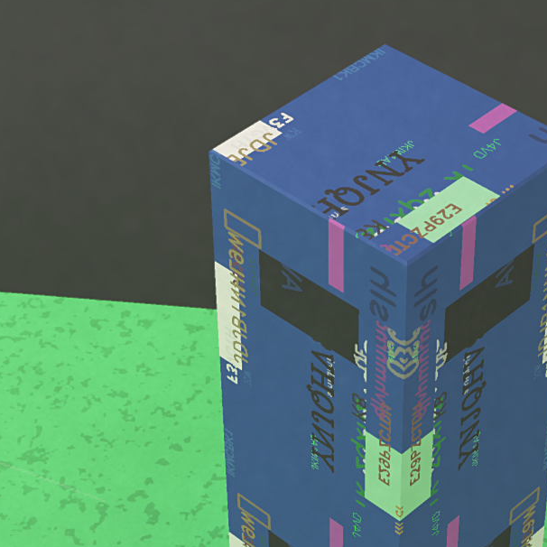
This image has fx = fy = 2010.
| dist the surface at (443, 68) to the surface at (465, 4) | 4 cm |
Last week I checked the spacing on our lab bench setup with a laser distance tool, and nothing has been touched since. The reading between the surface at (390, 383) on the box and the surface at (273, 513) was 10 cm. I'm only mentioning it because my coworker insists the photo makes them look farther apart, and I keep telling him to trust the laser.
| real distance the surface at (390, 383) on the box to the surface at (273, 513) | 10 cm |
